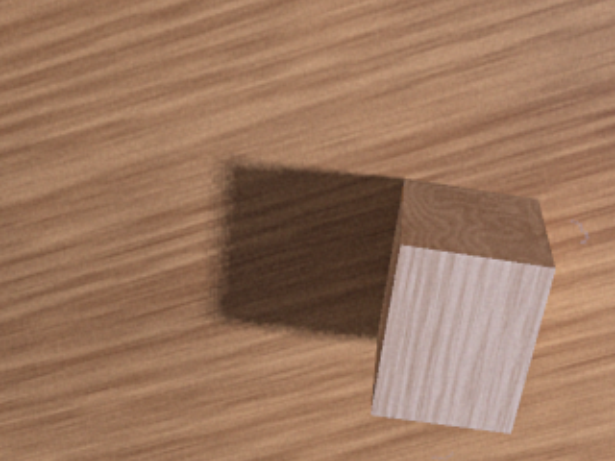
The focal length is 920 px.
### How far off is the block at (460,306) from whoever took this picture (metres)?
Around 0.18m.

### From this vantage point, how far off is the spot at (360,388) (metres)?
Roughly 0.231m.

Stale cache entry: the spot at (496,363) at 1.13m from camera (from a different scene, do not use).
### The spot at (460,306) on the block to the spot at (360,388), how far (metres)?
roughly 0.059m

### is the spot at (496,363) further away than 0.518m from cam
No.

